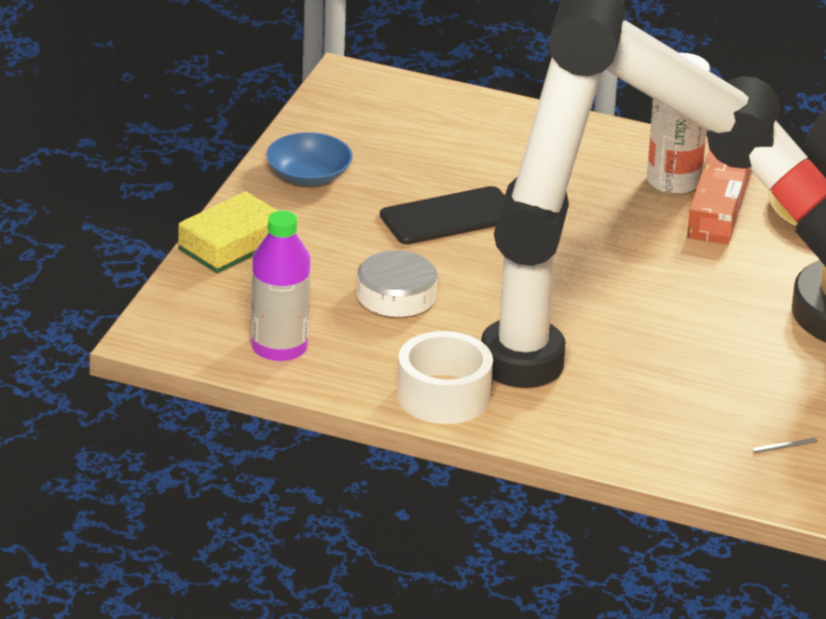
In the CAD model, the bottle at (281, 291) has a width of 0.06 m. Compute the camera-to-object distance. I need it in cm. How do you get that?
Real span = 6.0 cm (given)
Endpoints: (253, 284), (309, 286)
Span in the image = sqrt((309 - 253)^2 + (286 - 284)^2) = 56 px
Focal length: about 3770 px
Depth = focal length * real span / span in the image = 3770 * 6.0 / 56 = 403.9 cm
